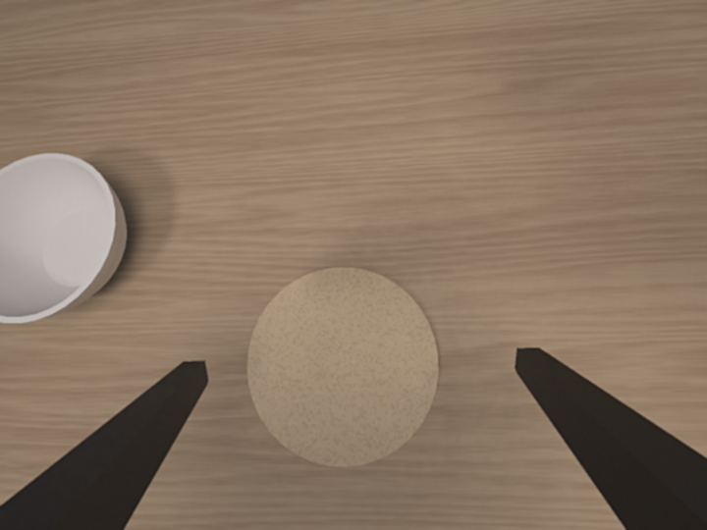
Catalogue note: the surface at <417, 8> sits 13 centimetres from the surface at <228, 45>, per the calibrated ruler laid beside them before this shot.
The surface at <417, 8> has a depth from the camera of 22.1 centimetres.
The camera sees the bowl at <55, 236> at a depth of 20.5 centimetres.
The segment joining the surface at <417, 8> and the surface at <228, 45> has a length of 13 centimetres.
